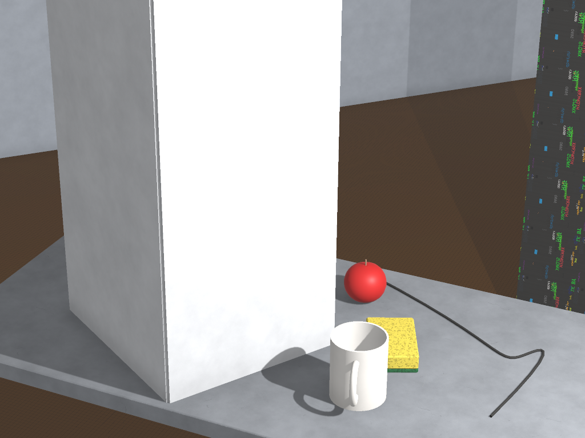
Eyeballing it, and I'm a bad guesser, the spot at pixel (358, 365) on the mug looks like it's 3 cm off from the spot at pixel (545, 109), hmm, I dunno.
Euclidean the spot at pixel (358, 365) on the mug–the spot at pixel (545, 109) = 170 cm
